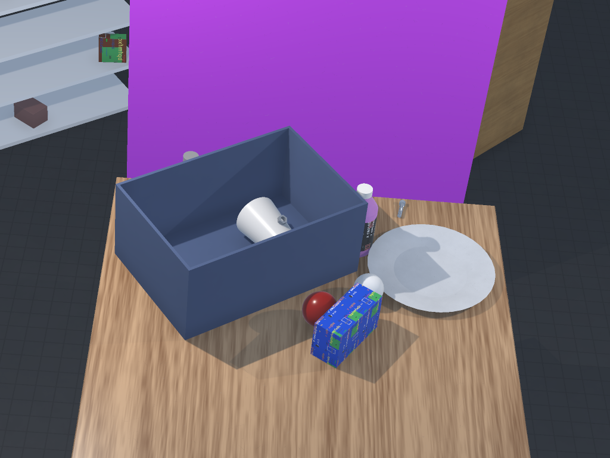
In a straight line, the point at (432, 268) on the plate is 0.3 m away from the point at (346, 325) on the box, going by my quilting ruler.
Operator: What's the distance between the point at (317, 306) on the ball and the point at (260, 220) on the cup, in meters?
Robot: 0.2 m
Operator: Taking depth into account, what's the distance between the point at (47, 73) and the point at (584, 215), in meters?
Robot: 1.4 m
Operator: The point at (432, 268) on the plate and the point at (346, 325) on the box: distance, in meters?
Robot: 0.3 m
